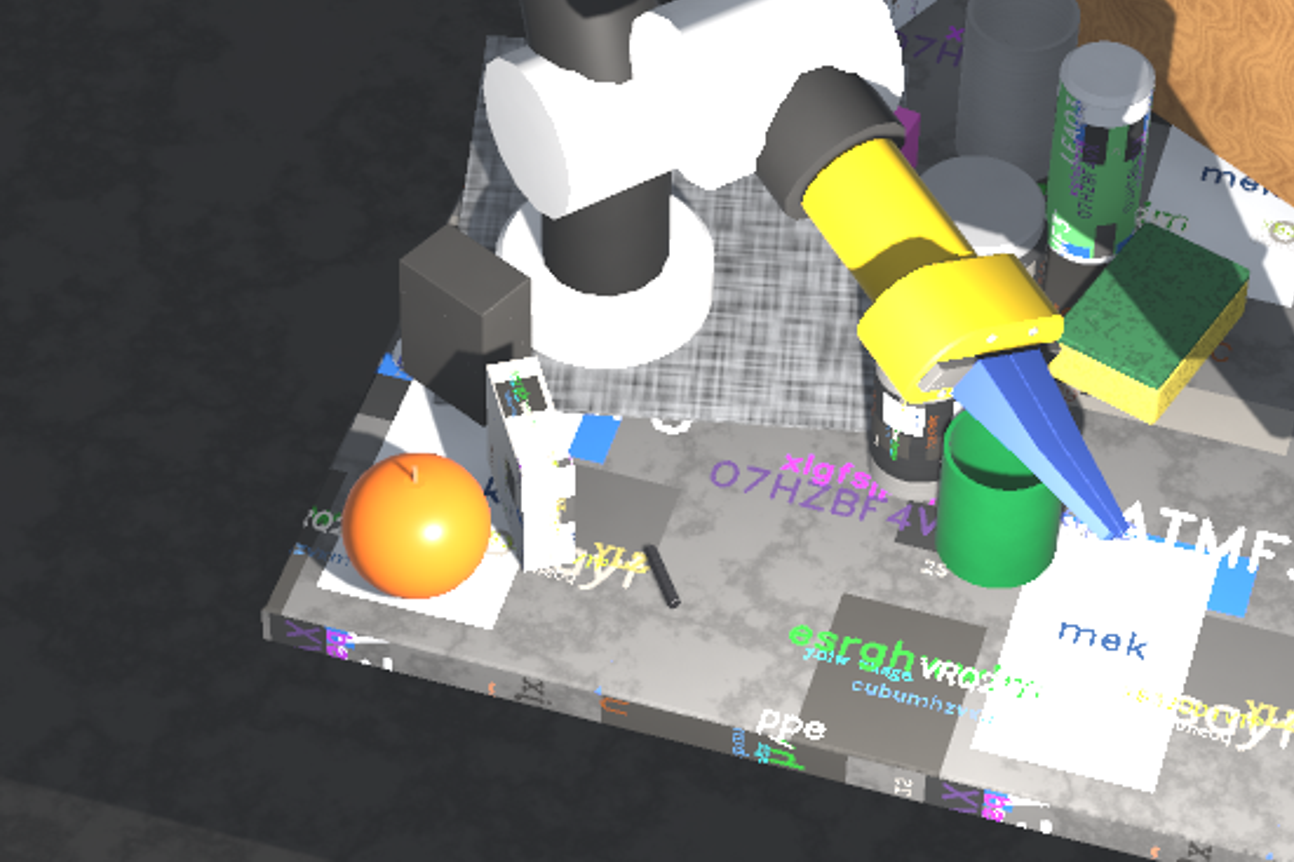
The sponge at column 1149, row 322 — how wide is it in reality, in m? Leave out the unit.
0.08

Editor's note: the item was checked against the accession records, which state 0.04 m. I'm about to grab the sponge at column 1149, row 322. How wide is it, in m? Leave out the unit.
0.04

